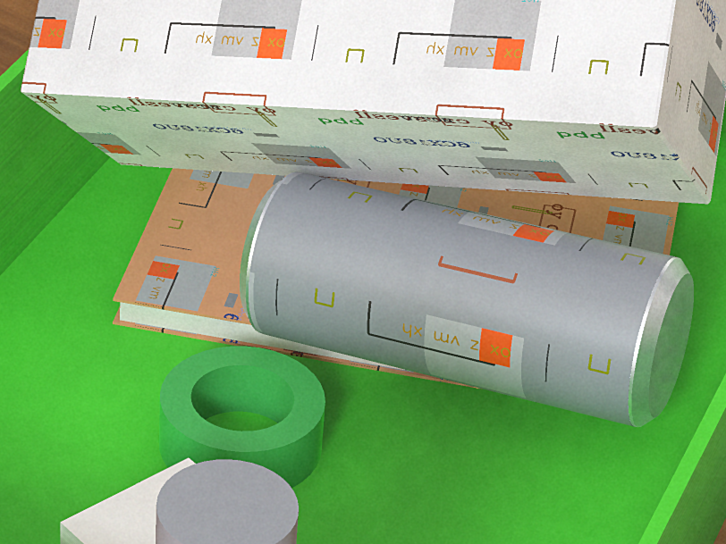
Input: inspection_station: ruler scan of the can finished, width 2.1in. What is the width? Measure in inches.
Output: It's 2.1in, as stated.
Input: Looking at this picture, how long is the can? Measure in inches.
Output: It's 5.6in long.
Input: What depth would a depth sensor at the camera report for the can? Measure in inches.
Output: It's 30.8in away.
